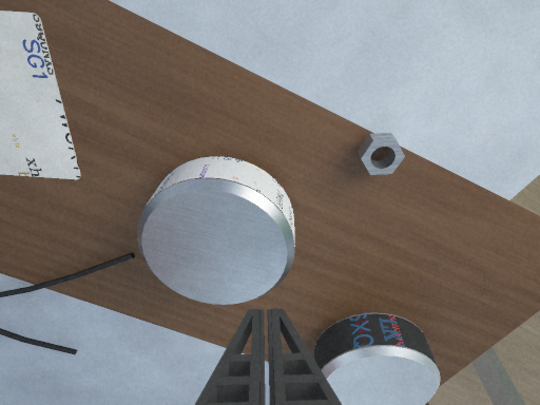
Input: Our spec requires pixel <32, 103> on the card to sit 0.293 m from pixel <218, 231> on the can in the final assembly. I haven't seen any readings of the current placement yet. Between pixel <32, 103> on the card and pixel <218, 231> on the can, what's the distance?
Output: It's about 0.119 m.
